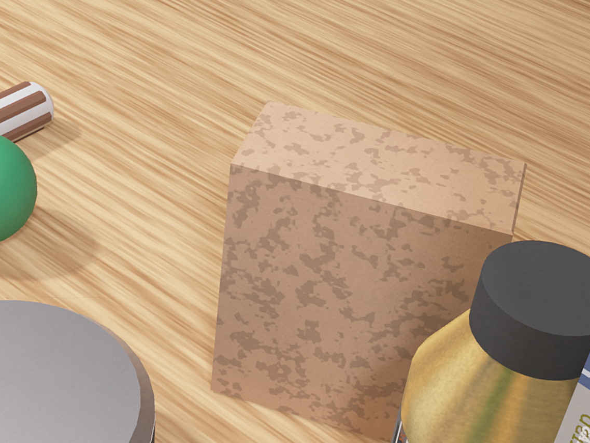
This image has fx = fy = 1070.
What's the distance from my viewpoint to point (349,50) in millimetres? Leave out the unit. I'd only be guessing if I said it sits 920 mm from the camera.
520
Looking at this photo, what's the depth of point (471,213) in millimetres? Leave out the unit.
276
